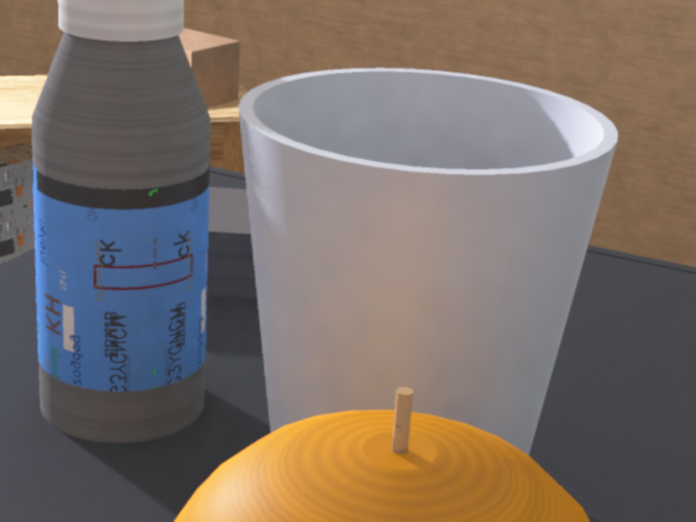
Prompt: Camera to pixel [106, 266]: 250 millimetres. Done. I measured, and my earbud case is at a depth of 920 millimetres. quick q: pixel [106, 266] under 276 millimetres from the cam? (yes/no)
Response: Yes

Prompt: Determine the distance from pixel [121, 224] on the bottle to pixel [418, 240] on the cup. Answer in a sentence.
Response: The Euclidean distance from pixel [121, 224] on the bottle to pixel [418, 240] on the cup measures 72 millimetres.

